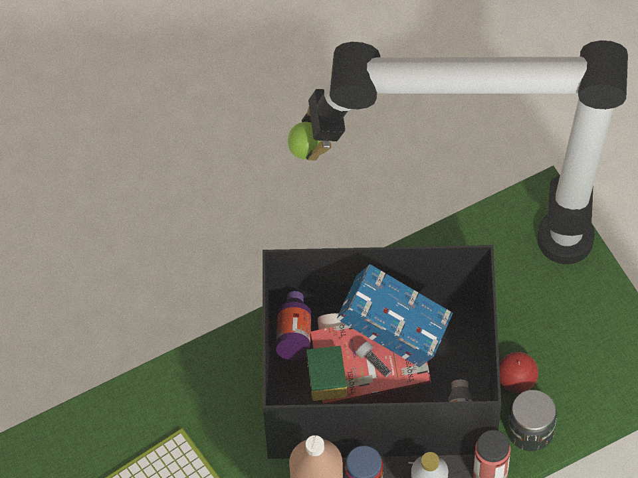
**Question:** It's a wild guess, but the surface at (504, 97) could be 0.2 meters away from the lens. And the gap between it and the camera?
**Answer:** Around 5.58 meters

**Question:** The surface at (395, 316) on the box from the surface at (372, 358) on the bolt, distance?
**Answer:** Around 0.1 meters

